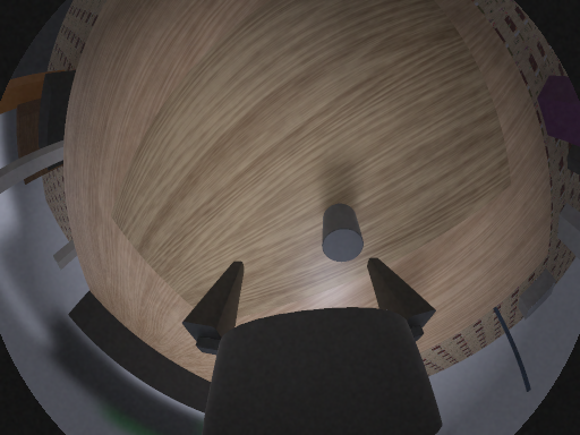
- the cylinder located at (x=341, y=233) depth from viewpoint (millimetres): 163
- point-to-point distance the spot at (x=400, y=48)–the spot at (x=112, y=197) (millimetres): 505
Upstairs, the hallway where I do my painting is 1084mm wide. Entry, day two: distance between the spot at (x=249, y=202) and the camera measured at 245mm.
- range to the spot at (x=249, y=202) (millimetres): 245
